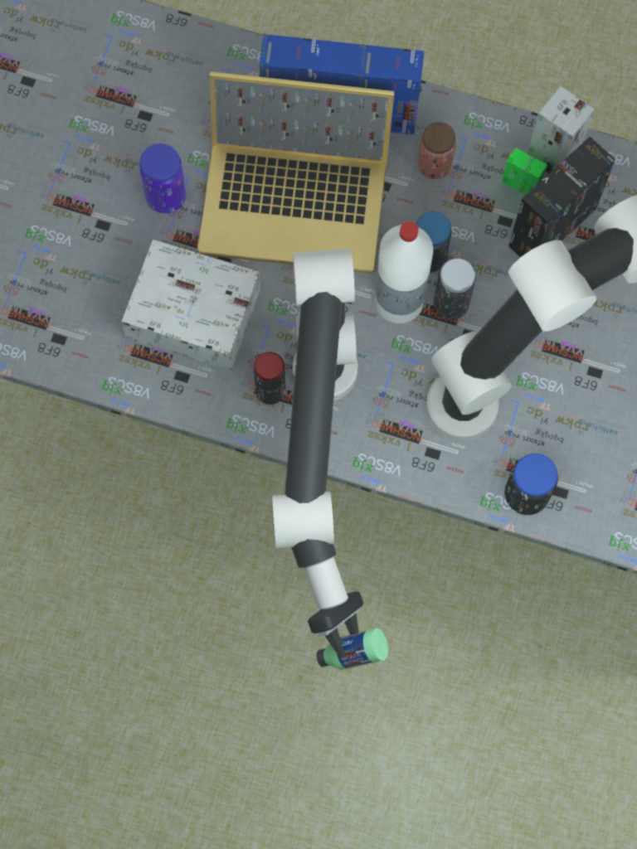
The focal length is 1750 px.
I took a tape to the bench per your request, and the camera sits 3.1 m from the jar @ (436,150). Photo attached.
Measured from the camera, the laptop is 3.2 m away.
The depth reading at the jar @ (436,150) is 3.1 m.
